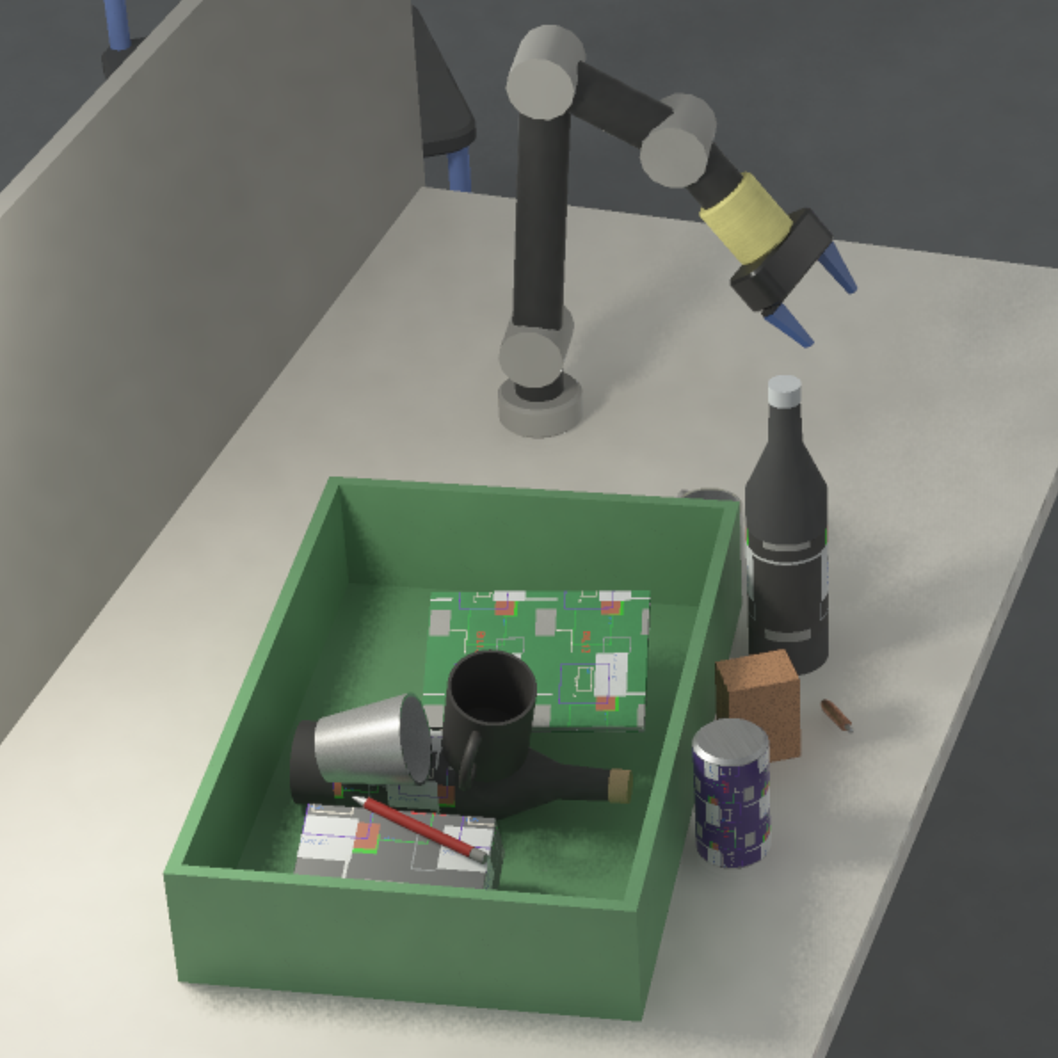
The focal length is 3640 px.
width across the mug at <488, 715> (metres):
0.07
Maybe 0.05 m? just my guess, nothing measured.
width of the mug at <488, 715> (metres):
0.07
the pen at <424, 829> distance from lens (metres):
3.1
